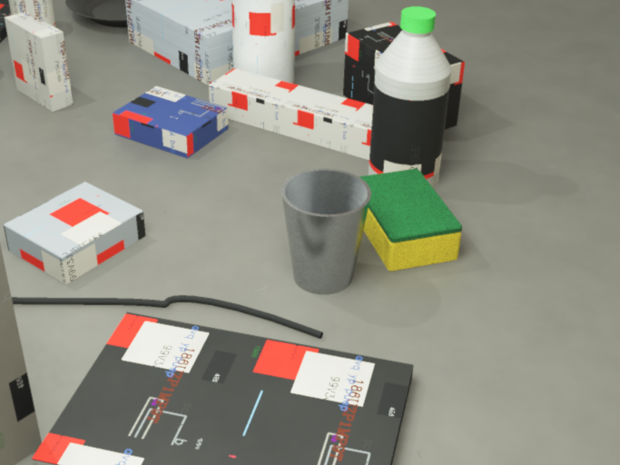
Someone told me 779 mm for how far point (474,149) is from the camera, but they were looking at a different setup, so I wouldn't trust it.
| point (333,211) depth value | 776 mm |
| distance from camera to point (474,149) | 965 mm |
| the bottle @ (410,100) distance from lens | 832 mm |
